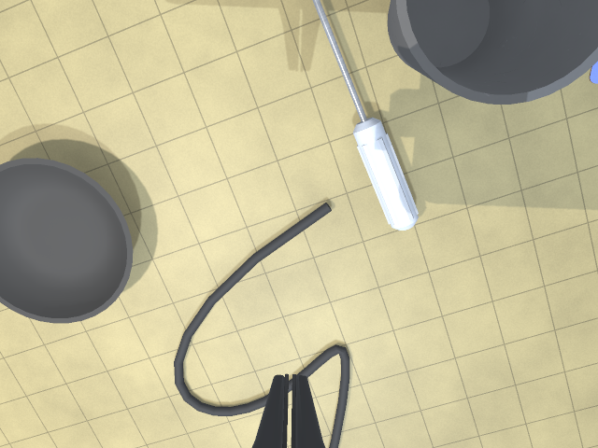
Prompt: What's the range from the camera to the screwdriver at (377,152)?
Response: Approx. 231 mm

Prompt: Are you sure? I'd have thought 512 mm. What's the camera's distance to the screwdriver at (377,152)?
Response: Approx. 231 mm

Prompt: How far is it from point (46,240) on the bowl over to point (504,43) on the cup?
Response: Approx. 249 mm

